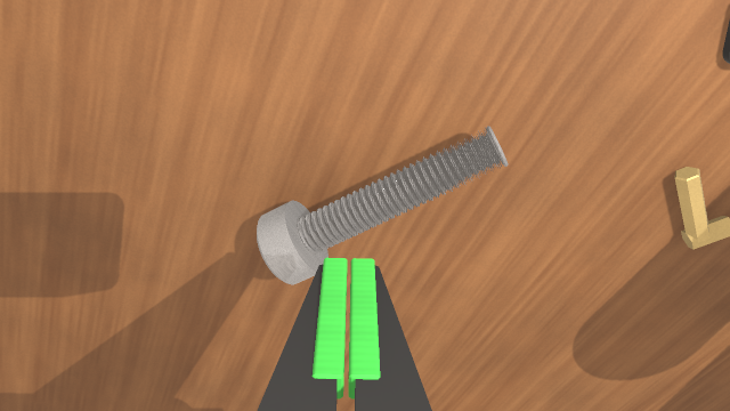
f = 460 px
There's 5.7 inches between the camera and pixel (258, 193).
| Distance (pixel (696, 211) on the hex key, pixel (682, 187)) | 0.4 inches |
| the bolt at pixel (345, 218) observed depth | 5.2 inches |
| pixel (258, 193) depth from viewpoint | 5.7 inches |
